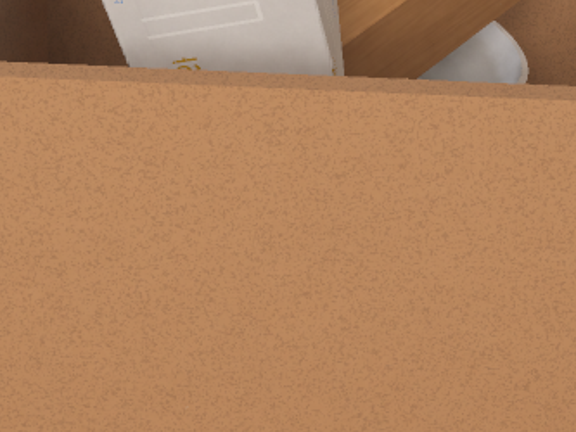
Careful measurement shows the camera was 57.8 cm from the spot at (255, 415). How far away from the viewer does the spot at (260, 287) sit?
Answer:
55.2 cm
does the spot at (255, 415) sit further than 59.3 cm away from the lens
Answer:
nope
